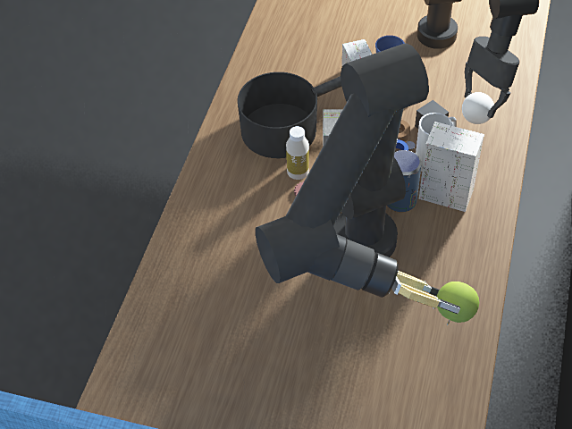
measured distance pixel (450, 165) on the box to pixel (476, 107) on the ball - 0.2 m
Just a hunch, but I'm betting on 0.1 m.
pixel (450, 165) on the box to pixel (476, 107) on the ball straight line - 0.2 m
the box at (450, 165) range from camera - 1.9 m
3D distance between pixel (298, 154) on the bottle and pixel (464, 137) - 0.3 m
